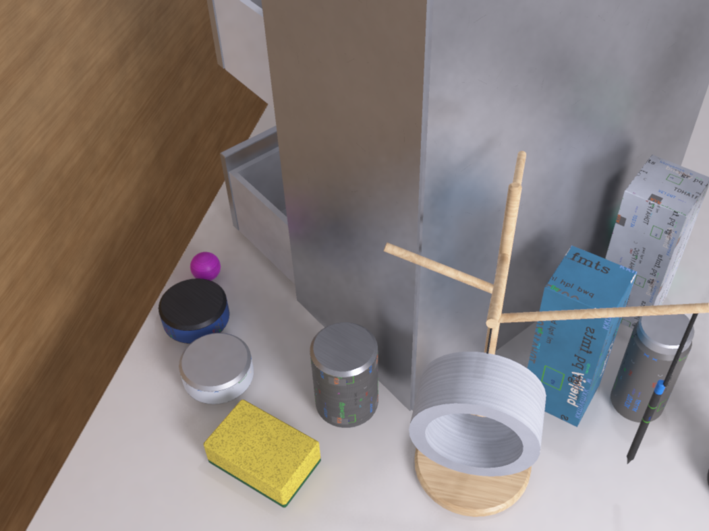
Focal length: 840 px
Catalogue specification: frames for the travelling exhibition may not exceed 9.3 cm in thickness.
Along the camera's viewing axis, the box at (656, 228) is 93.6 cm out.
